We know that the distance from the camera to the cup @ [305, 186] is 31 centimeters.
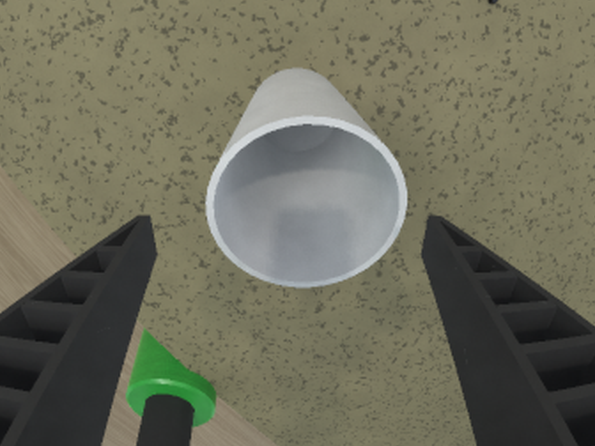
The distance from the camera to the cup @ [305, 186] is 31 centimeters.
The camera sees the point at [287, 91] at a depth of 24.2 centimeters.
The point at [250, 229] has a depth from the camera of 25.7 centimeters.
